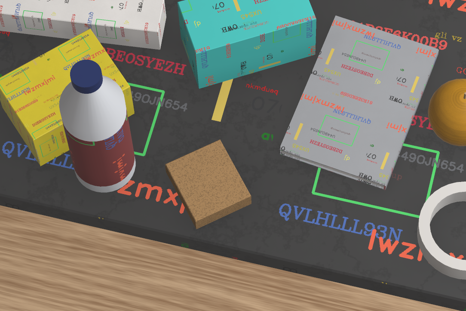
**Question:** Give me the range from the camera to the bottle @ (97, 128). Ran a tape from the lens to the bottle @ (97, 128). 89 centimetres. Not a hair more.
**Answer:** It's 89 centimetres.

